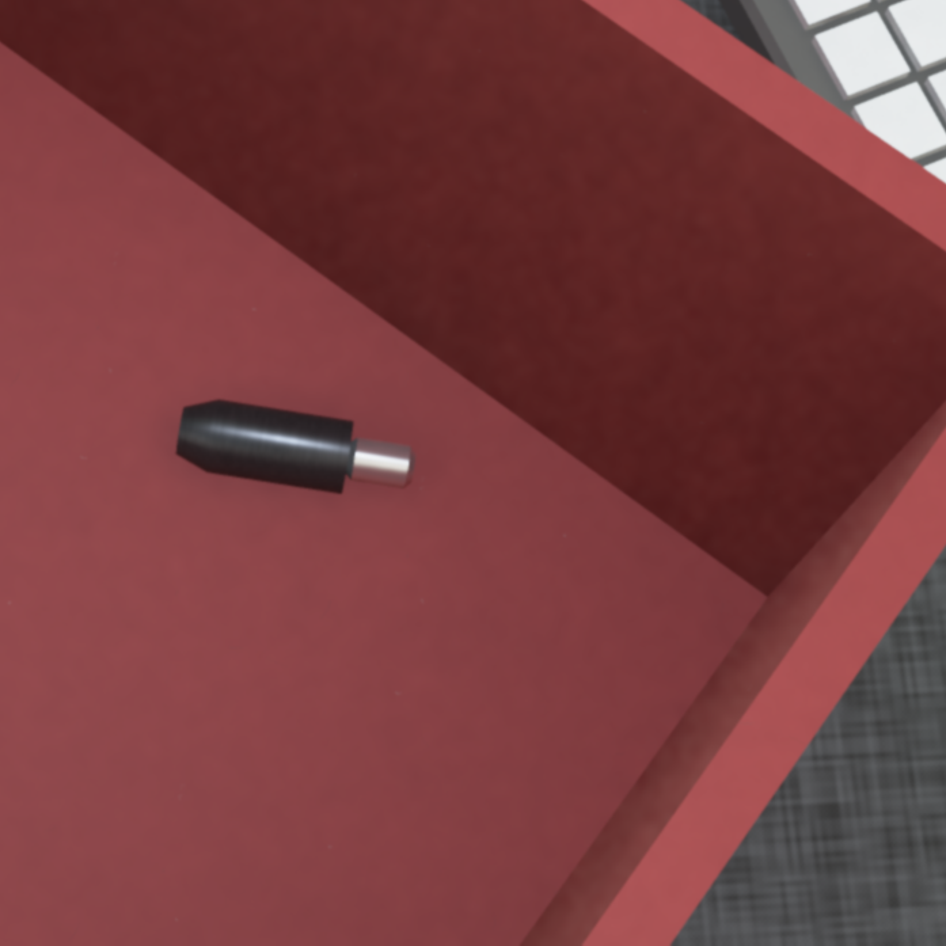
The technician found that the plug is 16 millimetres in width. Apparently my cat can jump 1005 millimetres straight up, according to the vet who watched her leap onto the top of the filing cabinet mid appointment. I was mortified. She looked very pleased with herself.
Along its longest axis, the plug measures 53 millimetres.
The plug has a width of 16 millimetres.
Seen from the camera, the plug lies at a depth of 540 millimetres.
